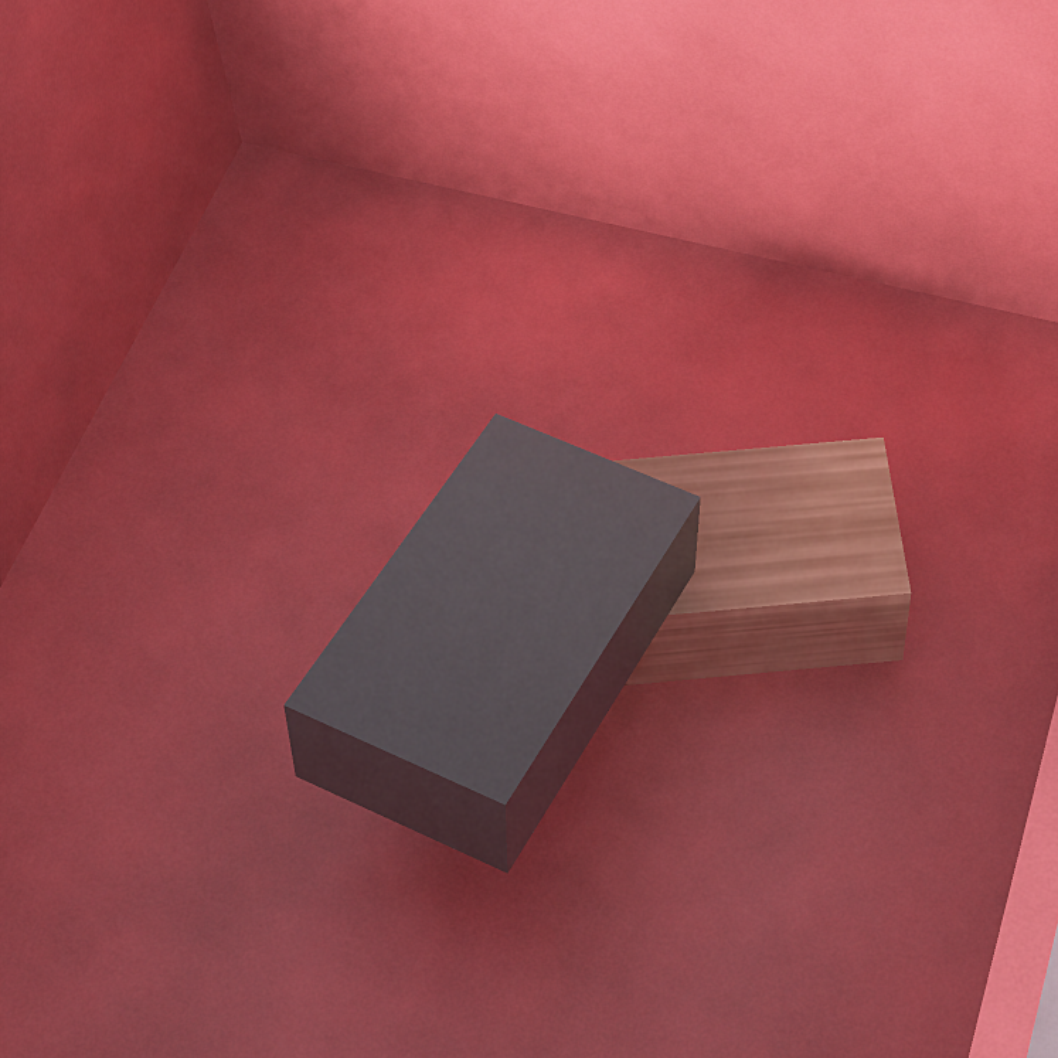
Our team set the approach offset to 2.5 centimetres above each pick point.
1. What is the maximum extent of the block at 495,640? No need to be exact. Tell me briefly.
The true length of the block at 495,640, not its pixel size, is 10 centimetres.
